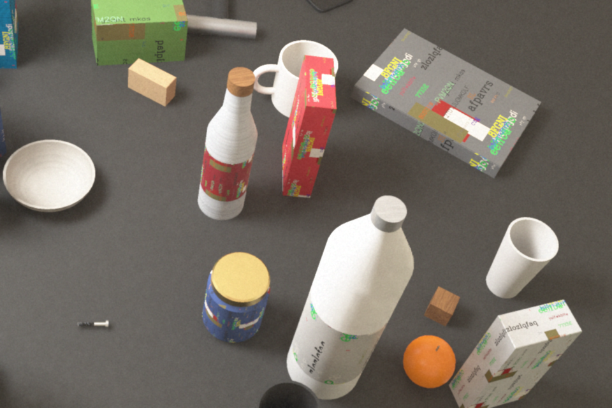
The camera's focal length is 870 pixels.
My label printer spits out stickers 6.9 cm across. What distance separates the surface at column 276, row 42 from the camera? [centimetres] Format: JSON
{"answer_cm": 134.5}

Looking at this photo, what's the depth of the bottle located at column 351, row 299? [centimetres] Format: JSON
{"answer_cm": 82.8}

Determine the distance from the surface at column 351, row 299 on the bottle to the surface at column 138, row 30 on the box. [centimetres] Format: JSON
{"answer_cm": 58.1}

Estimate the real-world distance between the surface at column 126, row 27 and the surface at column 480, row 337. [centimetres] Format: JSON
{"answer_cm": 63.4}

